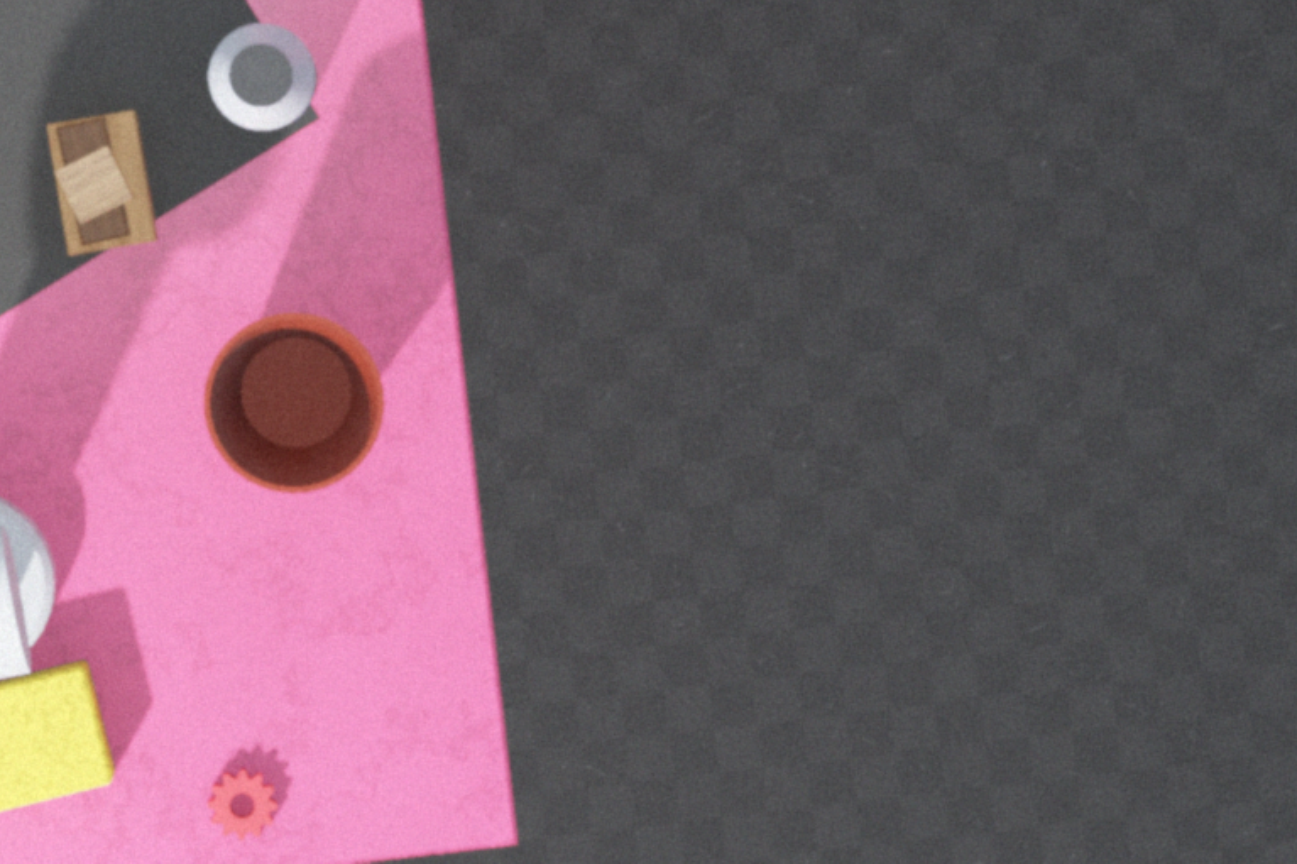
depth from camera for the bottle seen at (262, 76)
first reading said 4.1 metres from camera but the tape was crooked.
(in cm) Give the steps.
True span ≈ 5.0 cm
Opposite edges: (210, 76), (315, 76)
Span in the image = 315 - 210 = 105 px
Focal length ≈ 5560 px
Depth = focal length * true span / span in the image = 5560 * 5.0 / 105 = 264.8 cm
